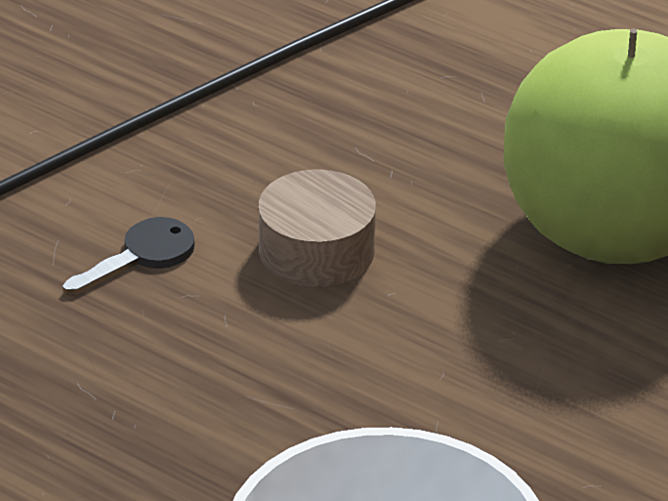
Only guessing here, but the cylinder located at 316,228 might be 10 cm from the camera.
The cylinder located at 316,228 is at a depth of 96.1 cm.
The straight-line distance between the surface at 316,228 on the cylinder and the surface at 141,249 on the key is 6.4 cm.
